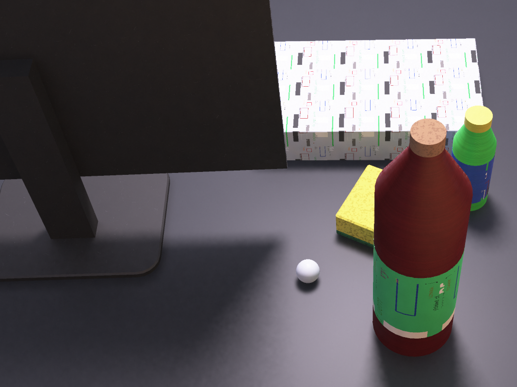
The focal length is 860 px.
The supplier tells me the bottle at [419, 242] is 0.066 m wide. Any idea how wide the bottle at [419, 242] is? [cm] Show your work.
True size = 6.6 cm (your figure)
No estimate is needed, so the answer is 6.6 cm.
